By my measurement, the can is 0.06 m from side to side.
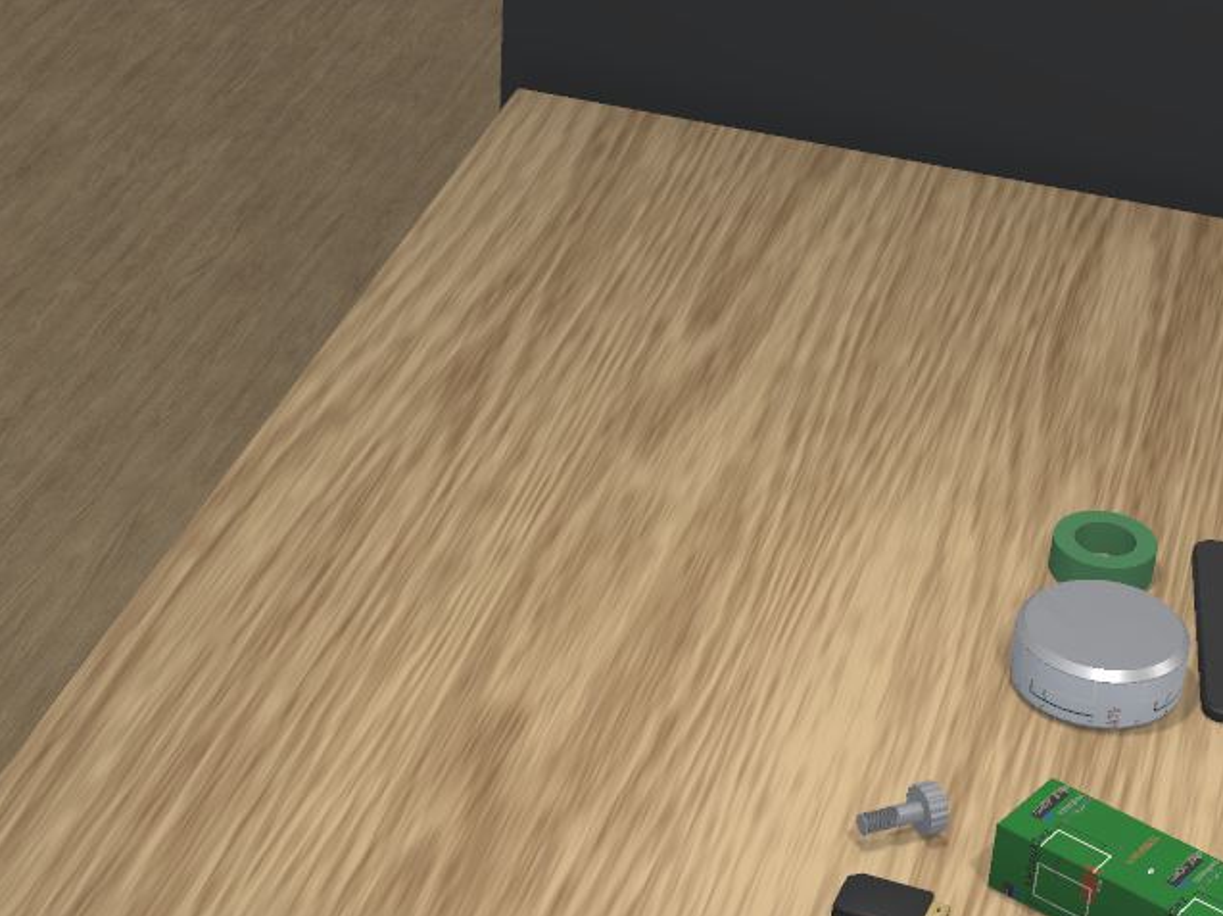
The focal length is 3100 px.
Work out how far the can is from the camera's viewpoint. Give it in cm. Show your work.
Real size ≈ 6.0 cm (given)
Edges: (1014, 638), (1186, 671)
Apparent size = √((1186 − 1014)² + (671 − 638)²) = 175 px
Depth = focal length × real size ÷ apparent size = 3100 × 6.0 ÷ 175 = 106.3 cm
